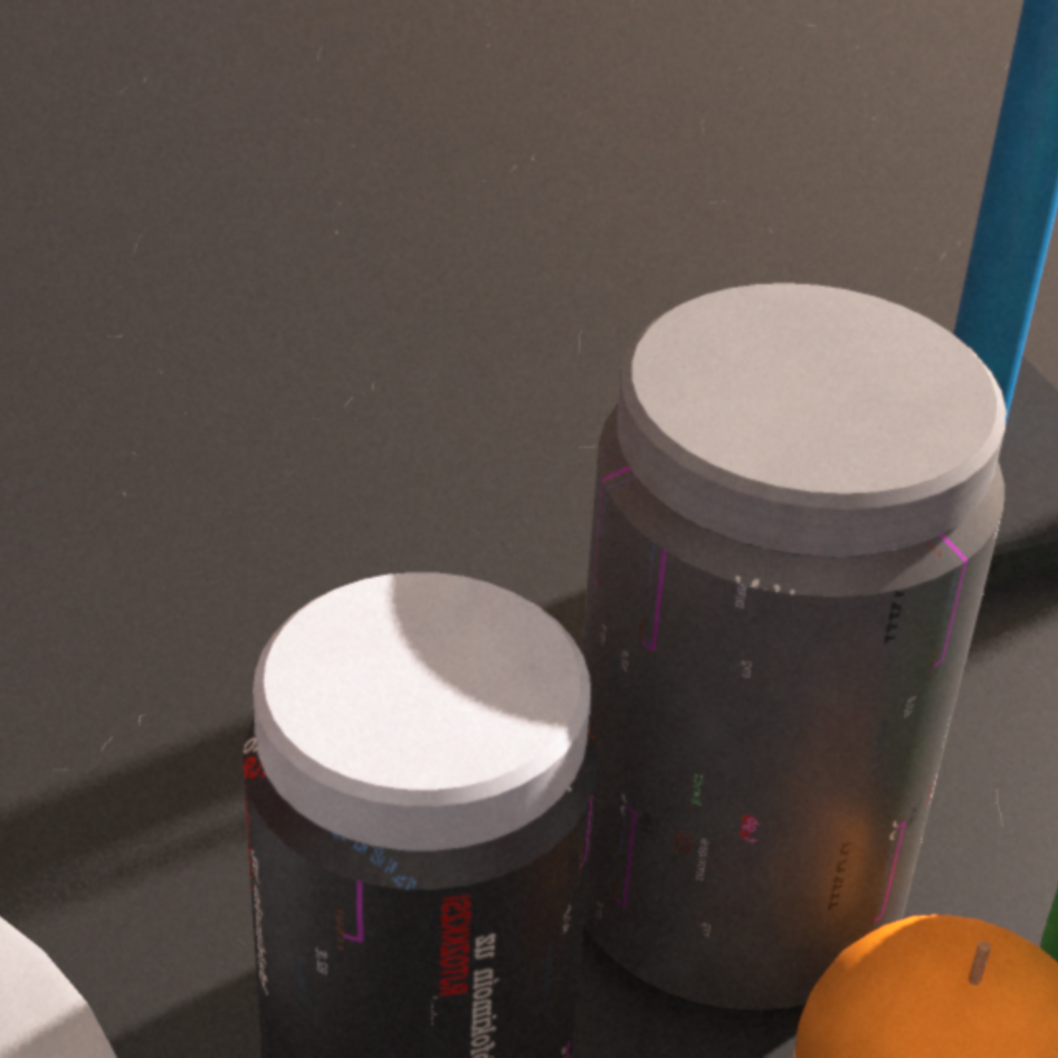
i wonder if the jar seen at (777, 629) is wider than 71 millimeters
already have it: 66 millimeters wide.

no

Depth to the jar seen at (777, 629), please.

approximately 324 millimeters

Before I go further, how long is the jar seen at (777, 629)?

approximately 136 millimeters

